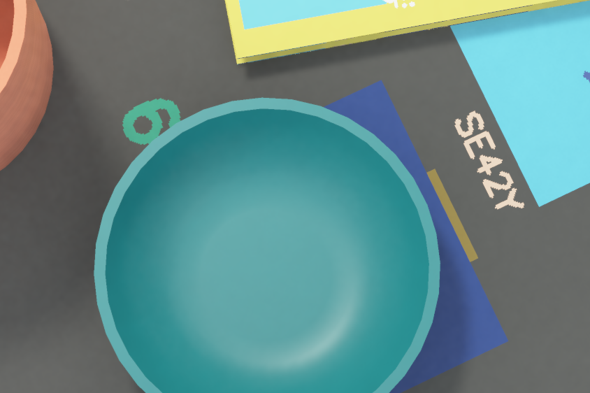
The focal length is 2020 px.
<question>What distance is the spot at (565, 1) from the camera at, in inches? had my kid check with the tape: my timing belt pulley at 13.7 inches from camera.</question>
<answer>About 22.8 inches</answer>
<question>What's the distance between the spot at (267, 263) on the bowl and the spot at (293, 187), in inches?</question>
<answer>About 0.9 inches</answer>
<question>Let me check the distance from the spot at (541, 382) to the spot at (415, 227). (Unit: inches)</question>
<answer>About 2.4 inches</answer>
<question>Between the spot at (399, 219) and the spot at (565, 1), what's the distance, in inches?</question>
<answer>About 3.3 inches</answer>
